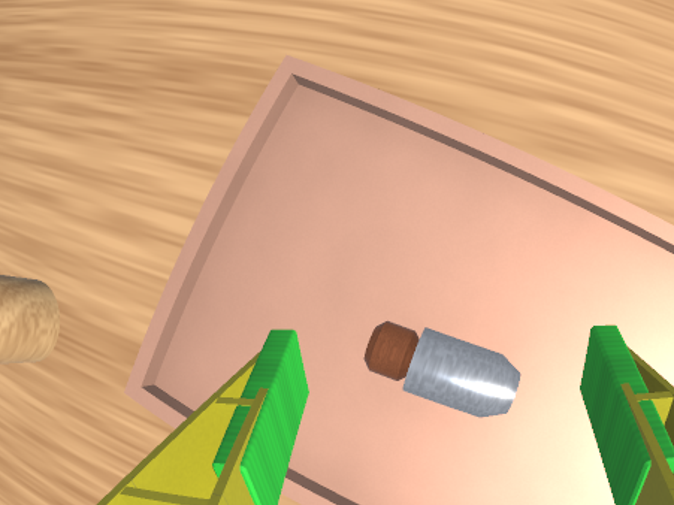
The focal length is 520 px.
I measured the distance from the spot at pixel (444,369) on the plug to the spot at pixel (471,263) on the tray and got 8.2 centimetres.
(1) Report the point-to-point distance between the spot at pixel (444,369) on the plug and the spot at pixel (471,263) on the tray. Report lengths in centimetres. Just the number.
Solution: 8.2
